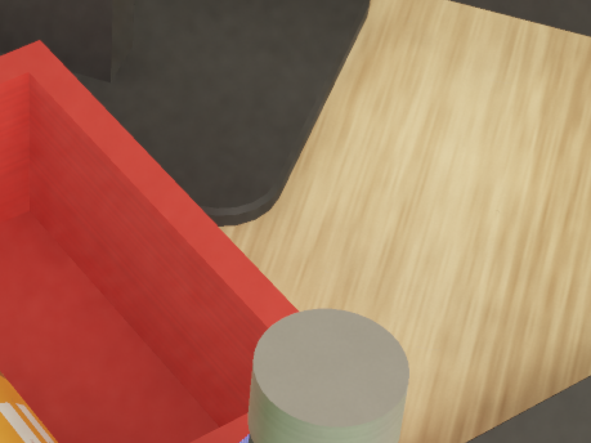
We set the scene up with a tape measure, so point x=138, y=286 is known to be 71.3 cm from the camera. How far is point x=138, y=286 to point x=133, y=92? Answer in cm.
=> 10.8
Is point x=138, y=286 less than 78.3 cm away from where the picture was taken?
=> yes
